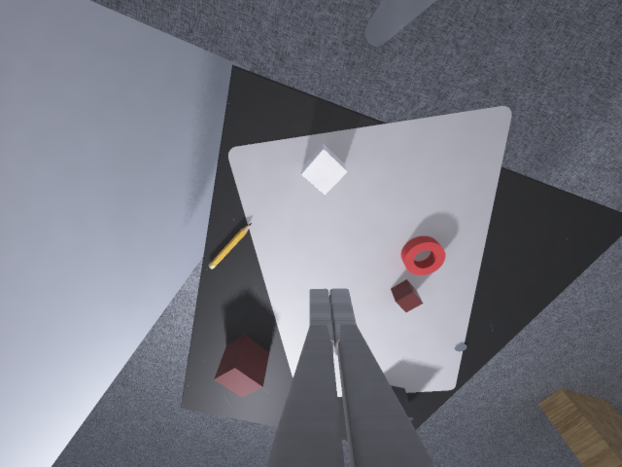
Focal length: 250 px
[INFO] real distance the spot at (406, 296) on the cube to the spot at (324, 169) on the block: 9.3 inches
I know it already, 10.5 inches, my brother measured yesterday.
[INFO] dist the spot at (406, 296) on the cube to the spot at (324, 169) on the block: 10.5 inches
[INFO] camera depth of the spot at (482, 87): 43.4 inches
